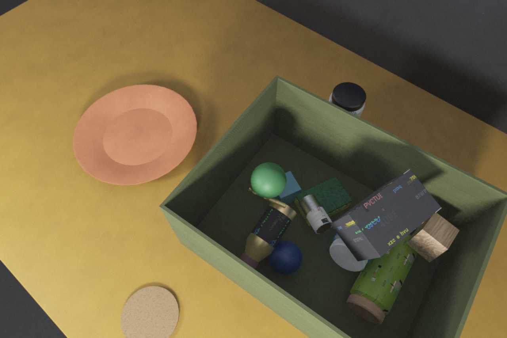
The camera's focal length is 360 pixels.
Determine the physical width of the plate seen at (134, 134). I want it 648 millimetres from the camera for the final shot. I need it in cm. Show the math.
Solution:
Distance: about 73.7 cm
Edge pixels: (78, 162), (190, 106)
Apparent span = sqrt((190 - 78)^2 + (162 - 106)^2) = 125 px
True span = distance * apparent span / focal length = 73.7 * 125 / 360 = 25.6 cm
